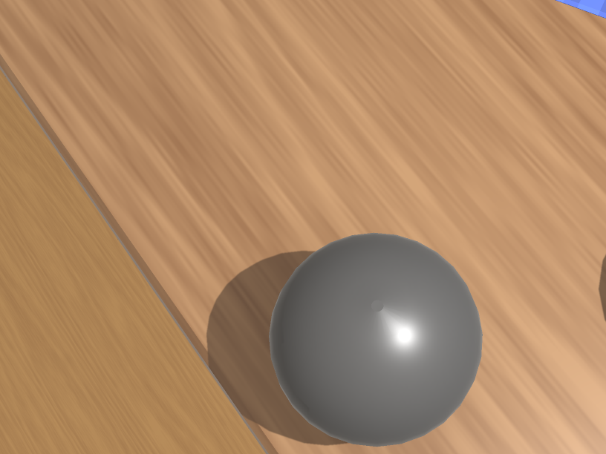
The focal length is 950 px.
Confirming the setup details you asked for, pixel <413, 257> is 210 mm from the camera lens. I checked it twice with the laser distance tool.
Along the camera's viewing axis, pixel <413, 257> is 210 mm out.
